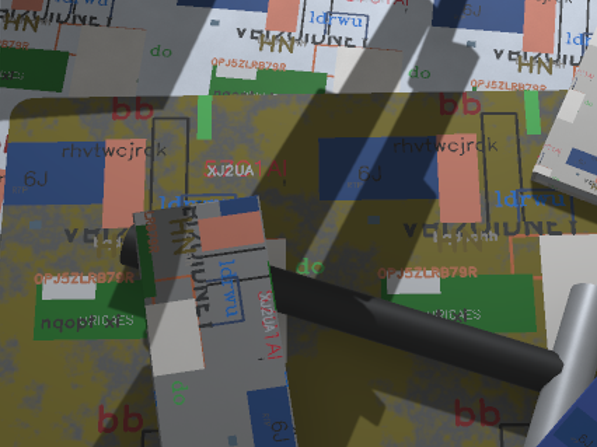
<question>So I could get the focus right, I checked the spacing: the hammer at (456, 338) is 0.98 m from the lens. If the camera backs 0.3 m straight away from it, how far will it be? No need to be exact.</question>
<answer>1.28 m</answer>
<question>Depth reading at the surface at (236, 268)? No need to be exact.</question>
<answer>Around 0.79 m</answer>
